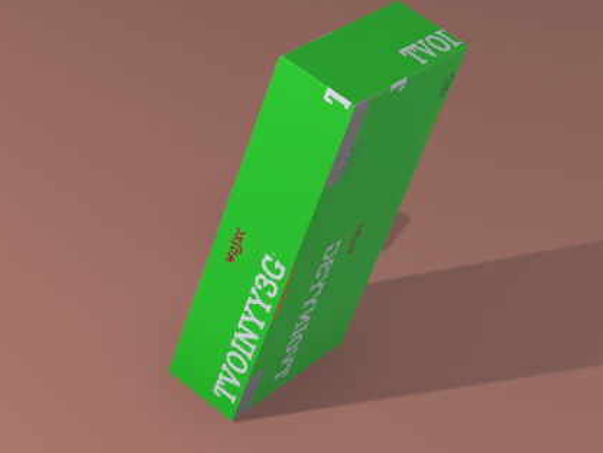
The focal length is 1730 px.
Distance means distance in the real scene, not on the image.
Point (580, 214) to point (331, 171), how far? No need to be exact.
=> Approx. 13 inches.
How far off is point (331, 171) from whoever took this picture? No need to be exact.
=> Approx. 28 inches.
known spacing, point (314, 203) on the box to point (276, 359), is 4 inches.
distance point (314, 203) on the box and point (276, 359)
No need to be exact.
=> 4 inches.
